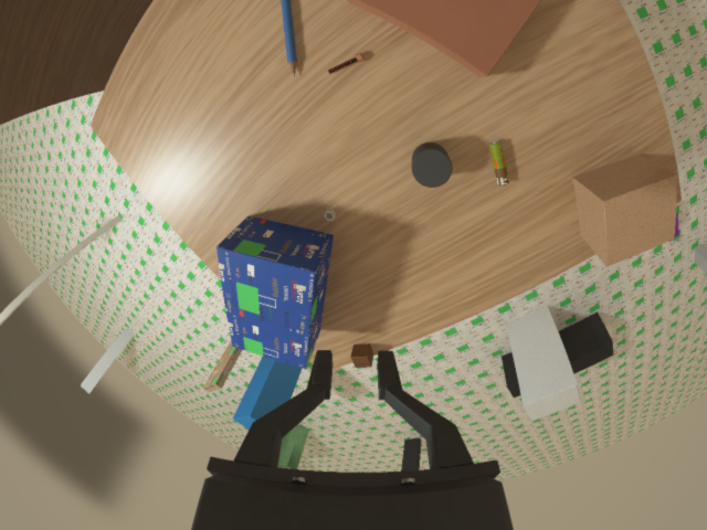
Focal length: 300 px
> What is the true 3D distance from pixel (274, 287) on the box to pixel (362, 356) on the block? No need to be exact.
21 cm
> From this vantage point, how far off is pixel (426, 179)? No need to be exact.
30 cm
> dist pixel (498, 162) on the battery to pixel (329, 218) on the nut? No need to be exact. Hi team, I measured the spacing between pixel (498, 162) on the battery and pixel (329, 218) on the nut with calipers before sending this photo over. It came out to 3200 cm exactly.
About 22 cm, going by the photo. Is 3200 cm a typo?
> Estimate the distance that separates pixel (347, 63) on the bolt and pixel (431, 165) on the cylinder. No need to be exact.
14 cm
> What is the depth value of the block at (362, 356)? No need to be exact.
48 cm
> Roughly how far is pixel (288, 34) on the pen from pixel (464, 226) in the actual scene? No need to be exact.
31 cm
